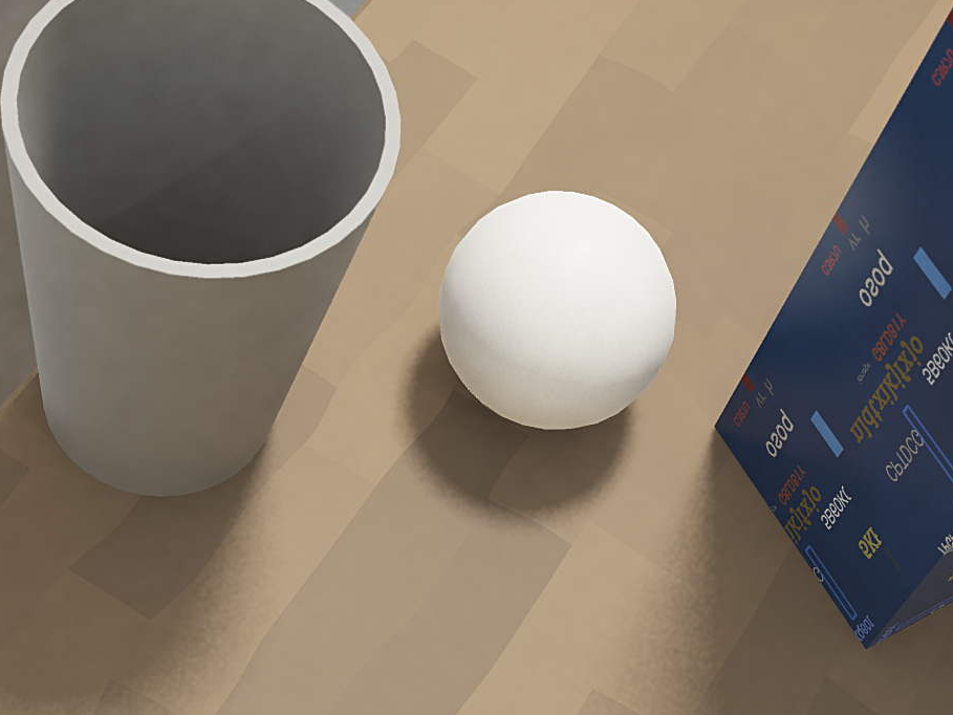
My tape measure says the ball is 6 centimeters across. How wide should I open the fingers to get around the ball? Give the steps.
Real size ~ 6.0 cm (your figure)
No estimate is needed, so the answer is 6.0 cm.
